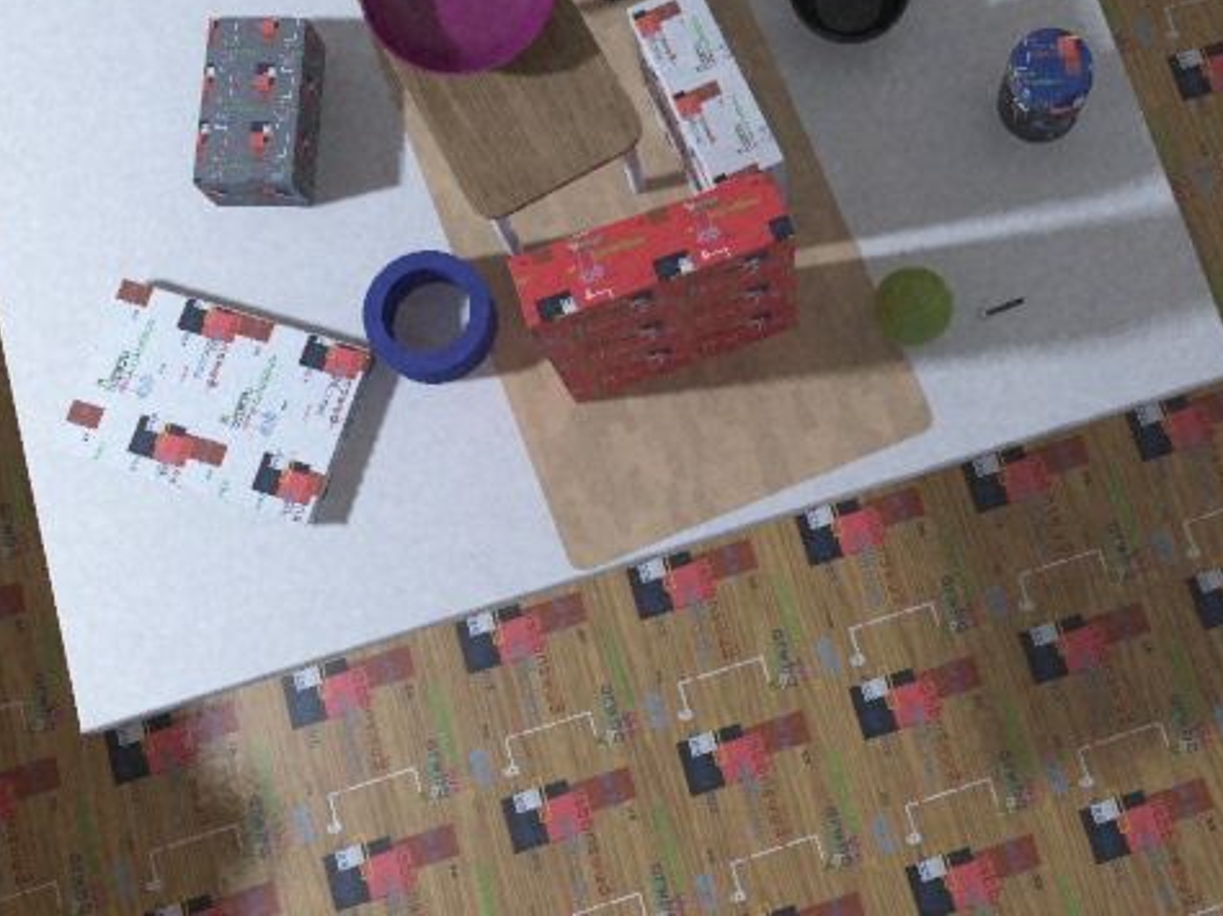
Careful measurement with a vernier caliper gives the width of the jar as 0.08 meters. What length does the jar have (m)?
0.12
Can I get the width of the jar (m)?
0.08
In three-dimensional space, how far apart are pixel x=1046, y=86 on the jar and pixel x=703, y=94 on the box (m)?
0.35
